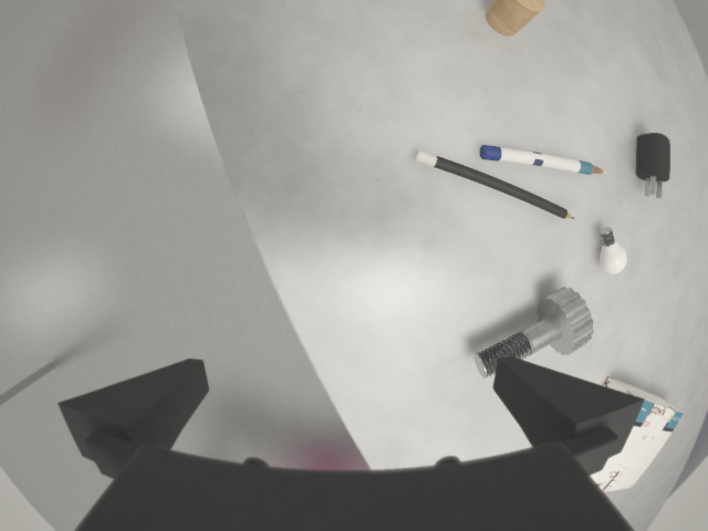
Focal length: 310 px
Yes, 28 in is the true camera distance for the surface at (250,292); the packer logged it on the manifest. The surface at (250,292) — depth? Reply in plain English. 28 in.
